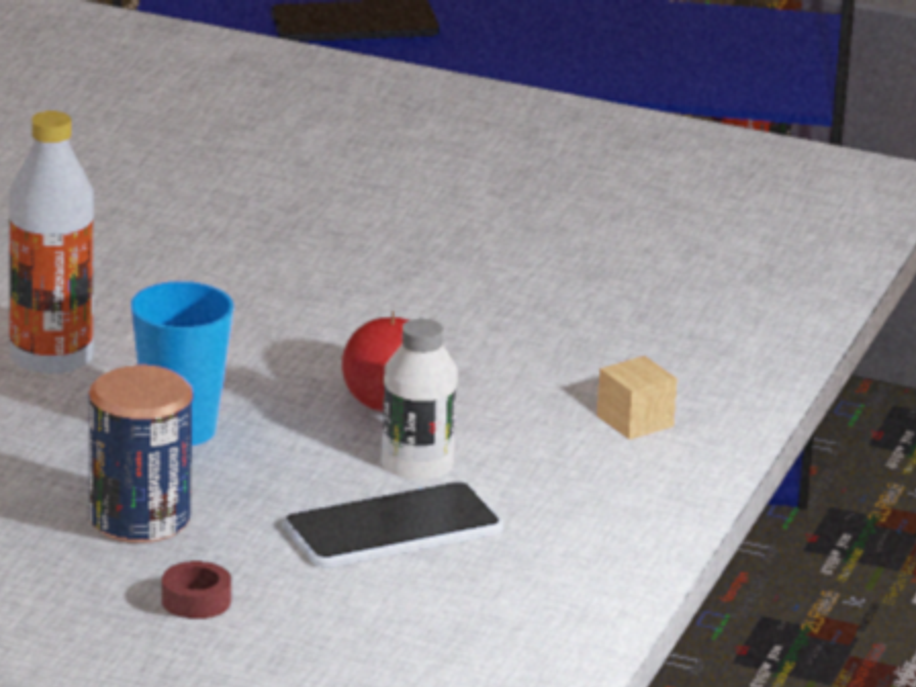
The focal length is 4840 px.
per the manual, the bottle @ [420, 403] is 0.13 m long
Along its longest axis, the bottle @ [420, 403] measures 0.13 m.
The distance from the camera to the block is 3.9 m.
